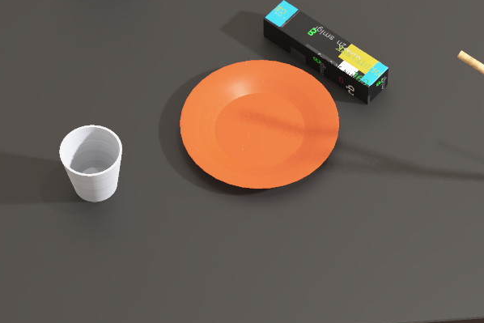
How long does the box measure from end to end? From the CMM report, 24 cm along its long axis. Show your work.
Actual span ≈ 24.0 cm (given)
So the length is 24.0 cm.
